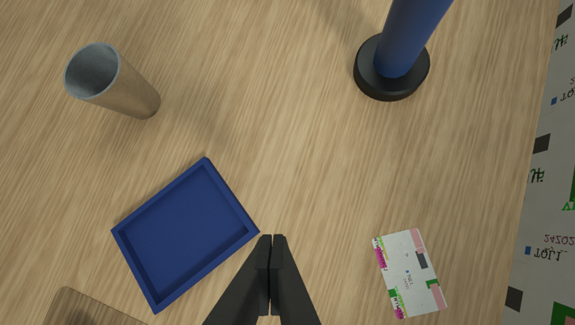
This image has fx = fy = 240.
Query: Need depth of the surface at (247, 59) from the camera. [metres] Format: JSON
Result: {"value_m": 0.354}
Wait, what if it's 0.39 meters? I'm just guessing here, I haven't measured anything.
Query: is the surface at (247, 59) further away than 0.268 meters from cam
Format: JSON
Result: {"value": true}
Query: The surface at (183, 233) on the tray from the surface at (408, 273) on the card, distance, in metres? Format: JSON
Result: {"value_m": 0.272}
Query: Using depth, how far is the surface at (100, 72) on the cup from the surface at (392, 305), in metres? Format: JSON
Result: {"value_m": 0.453}
